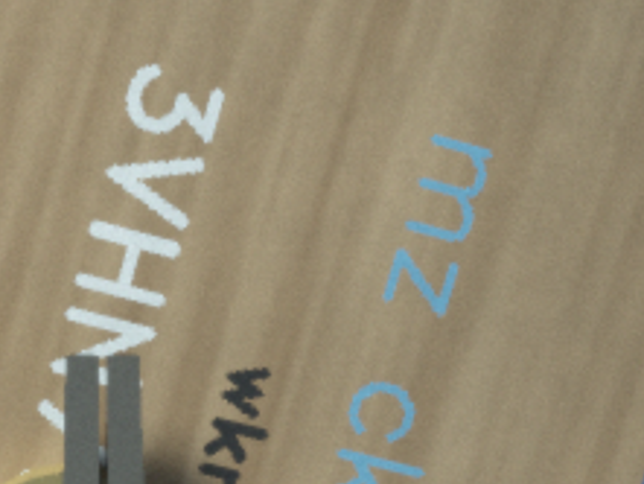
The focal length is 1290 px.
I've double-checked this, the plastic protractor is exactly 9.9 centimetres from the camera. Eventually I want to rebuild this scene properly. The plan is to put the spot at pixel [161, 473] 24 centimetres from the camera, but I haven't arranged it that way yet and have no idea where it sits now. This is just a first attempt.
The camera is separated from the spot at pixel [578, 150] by 17 centimetres.
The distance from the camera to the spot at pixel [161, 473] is 16.2 centimetres.
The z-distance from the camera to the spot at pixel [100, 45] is 15.2 centimetres.
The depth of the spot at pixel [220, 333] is 16.1 centimetres.
